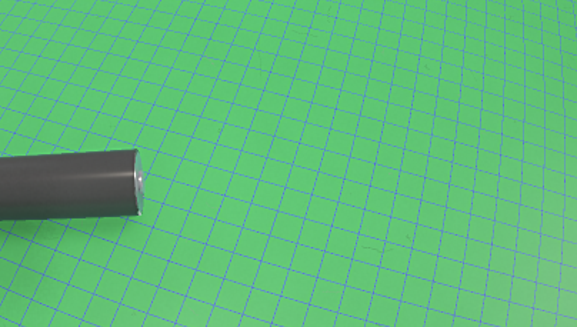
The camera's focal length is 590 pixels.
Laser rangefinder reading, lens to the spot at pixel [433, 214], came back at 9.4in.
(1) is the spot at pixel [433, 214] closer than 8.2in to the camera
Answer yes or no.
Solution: no
